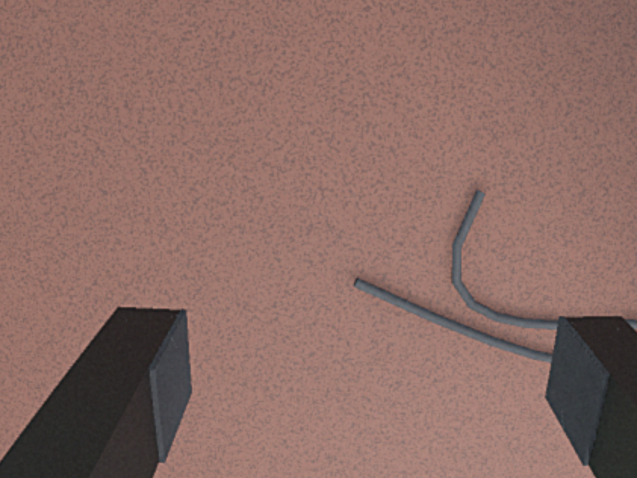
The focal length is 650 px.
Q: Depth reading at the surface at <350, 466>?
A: Close to 0.304 metres.
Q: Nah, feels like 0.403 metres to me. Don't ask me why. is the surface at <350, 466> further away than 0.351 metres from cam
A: nope
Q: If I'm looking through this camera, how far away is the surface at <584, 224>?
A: Estimated at 0.275 metres.
